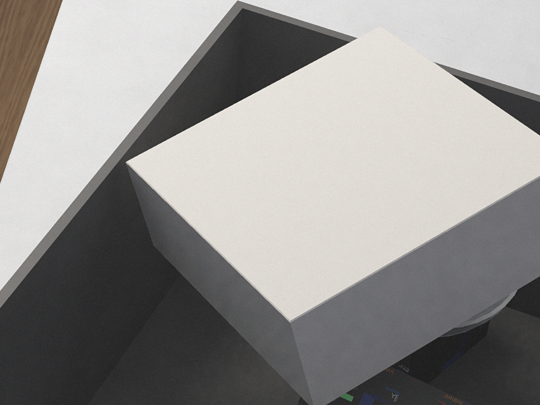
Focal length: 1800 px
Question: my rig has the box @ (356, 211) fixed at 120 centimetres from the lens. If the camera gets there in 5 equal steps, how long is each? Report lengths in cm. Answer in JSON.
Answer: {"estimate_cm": 24}

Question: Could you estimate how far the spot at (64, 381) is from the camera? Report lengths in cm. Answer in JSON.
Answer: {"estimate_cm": 134.3}

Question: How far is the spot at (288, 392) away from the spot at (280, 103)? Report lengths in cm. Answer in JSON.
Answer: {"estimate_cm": 25.6}

